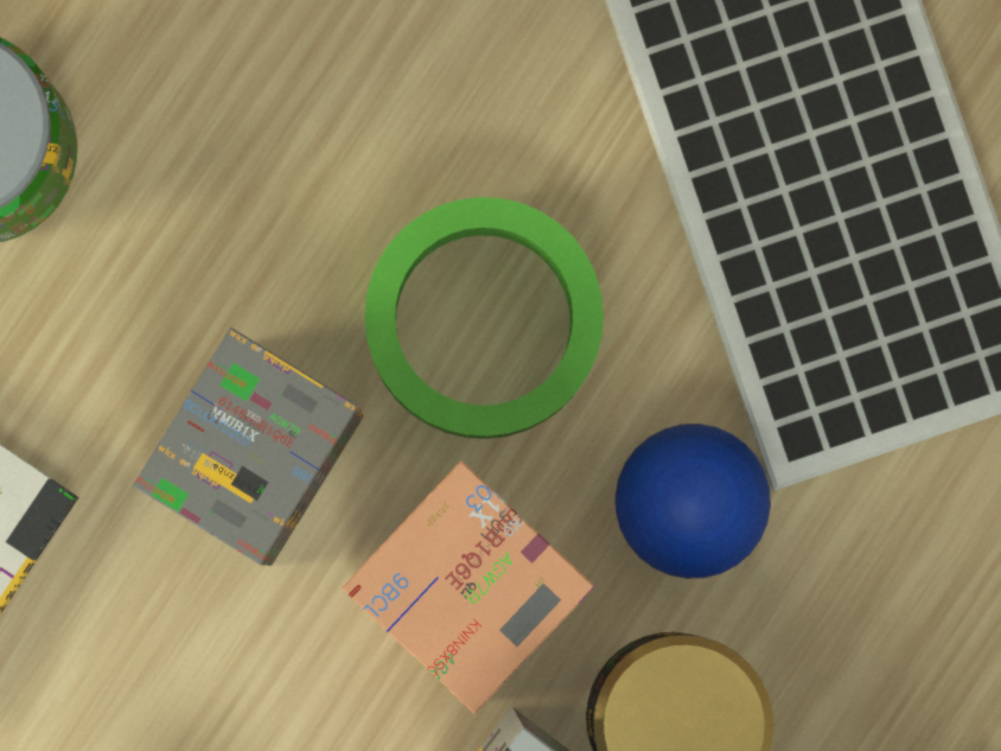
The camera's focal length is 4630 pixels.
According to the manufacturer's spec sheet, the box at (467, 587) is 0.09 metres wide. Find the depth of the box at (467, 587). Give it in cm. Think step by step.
Real size = 9.0 cm, as given
Edge pixels: (401, 524), (534, 649)
Apparent size = sqrt((534 - 401)^2 + (649 - 524)^2) = 183 px
Distance = focal length * real size / apparent size = 4630 * 9.0 / 183 = 227.7 cm
